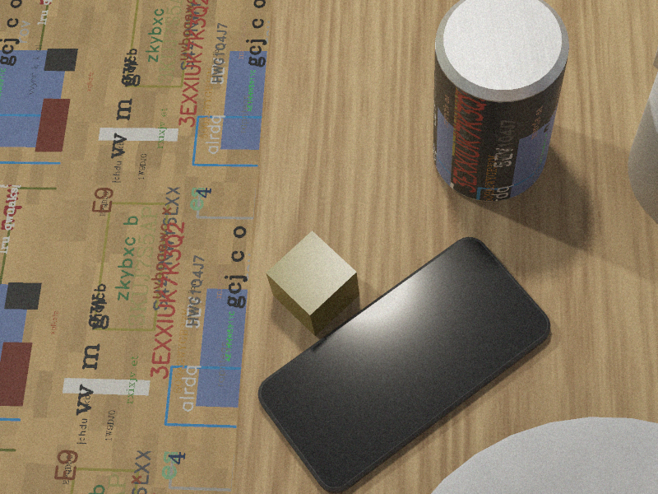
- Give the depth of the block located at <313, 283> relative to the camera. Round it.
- 25 inches
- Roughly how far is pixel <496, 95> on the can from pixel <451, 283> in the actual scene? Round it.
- 5 inches
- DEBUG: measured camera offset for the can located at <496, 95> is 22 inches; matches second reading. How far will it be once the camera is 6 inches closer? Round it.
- 16 inches
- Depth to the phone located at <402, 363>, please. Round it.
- 25 inches
